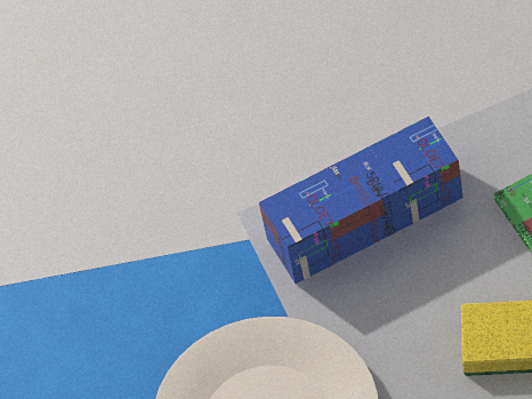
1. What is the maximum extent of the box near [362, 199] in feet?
0.7
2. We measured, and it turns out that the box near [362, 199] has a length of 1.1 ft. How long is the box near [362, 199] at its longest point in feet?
1.1
